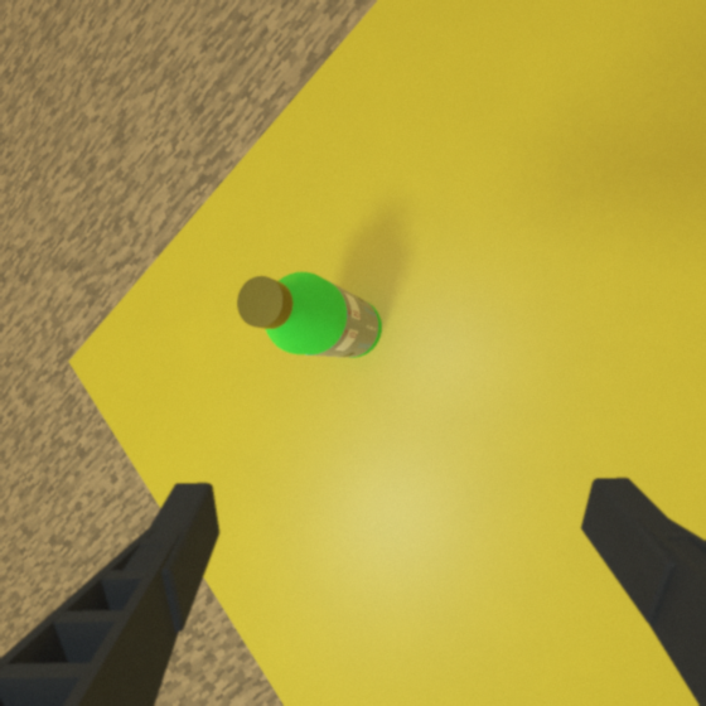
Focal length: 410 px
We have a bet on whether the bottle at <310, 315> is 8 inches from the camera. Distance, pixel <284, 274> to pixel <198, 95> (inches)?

Around 50 inches.

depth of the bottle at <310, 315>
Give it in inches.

It's about 10 inches away.

